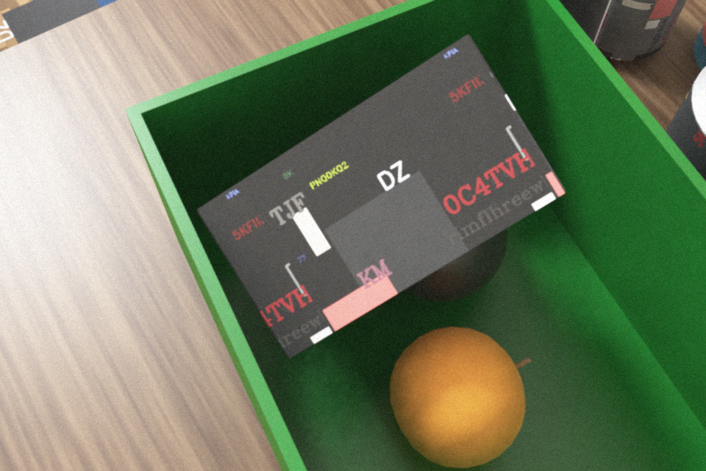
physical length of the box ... 0.127 m
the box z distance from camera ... 0.326 m
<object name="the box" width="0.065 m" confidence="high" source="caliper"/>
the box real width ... 0.065 m
